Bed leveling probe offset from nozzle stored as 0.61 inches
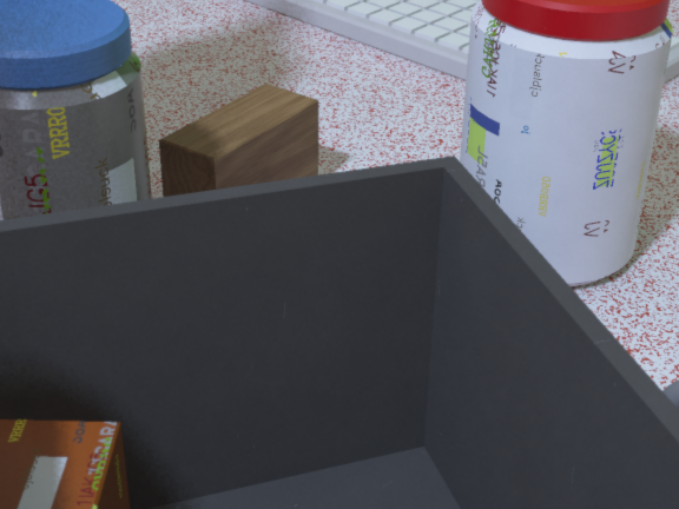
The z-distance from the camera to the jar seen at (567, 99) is 18.6 inches.
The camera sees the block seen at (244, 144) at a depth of 21.1 inches.
